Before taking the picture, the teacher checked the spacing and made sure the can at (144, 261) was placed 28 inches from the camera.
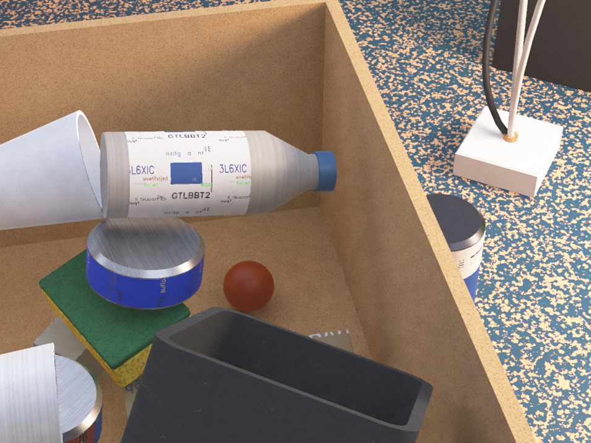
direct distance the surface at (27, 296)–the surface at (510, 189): 15 inches.
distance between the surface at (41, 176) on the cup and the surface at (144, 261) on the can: 3 inches.
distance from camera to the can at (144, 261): 28 inches.
